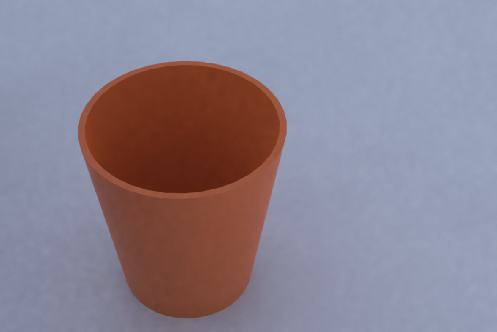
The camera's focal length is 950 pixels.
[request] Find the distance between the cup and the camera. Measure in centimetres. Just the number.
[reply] 45.7
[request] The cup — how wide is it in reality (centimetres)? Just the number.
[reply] 8.1
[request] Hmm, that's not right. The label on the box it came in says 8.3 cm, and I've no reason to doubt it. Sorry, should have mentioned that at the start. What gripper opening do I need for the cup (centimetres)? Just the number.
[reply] 8.3
